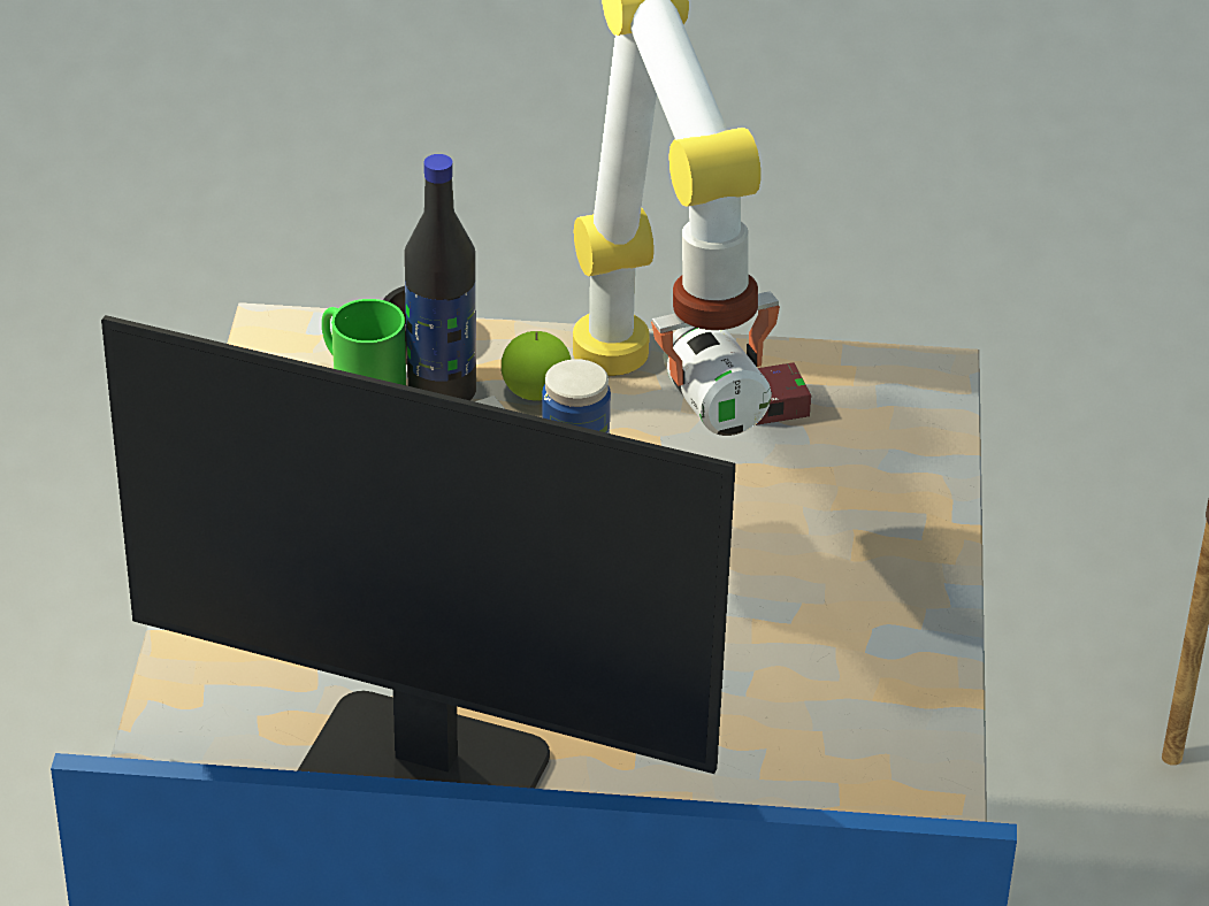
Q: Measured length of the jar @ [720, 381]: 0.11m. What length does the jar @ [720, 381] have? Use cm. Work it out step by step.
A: Actual size = 11.0 cm (given)
So the length is 11.0 cm.
